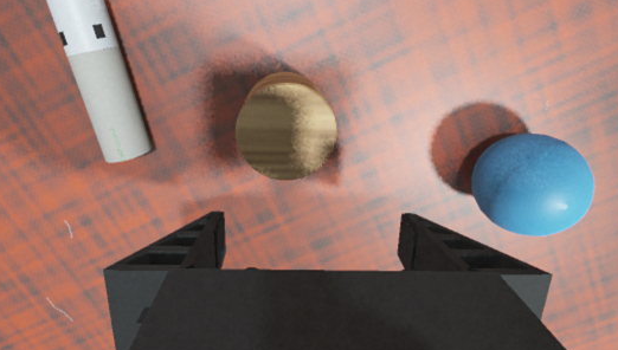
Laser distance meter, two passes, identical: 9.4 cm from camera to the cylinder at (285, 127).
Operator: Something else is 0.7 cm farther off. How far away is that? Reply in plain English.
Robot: That comes to 10.1 cm.
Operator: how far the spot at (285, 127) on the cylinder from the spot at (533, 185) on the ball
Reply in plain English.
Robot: The vector from the spot at (285, 127) on the cylinder to the spot at (533, 185) on the ball has a length of 6.5 cm.
